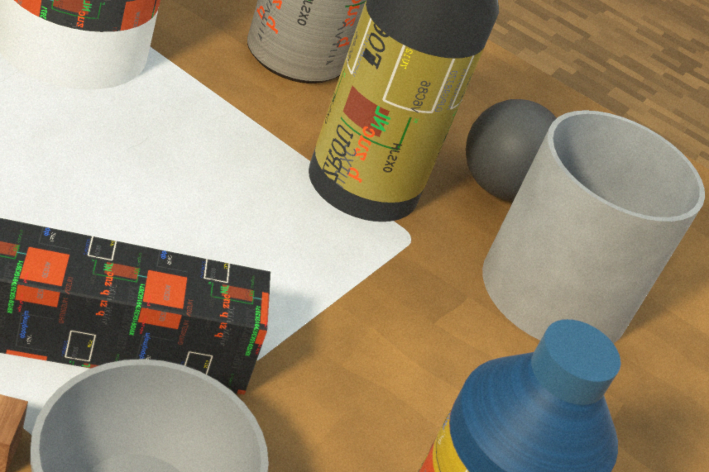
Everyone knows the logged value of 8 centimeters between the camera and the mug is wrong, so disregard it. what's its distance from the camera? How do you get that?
True size ~ 13.0 cm
Edge pixels: (539, 339), (645, 127)
Apparent size = sqrt((645 - 539)**2 + (339 - 127)**2) = 237 px
Focal length ~ 1180 px
Distance = focal length * true size / apparent size = 1180 * 13.0 / 237 = 64.7 cm
